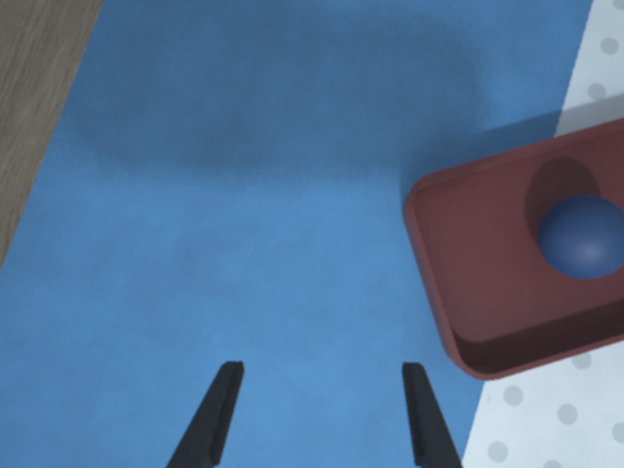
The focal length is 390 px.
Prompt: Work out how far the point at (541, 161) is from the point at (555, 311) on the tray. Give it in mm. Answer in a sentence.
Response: In the real scene, the point at (555, 311) on the tray and the point at (541, 161) are separated by 85 millimetres, point to point.

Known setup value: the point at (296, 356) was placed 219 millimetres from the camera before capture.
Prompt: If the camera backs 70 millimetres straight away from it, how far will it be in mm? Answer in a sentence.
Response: Going by the figure you gave, it's 289 millimetres.

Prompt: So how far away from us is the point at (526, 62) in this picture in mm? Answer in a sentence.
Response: The depth of the point at (526, 62) is 226 millimetres.

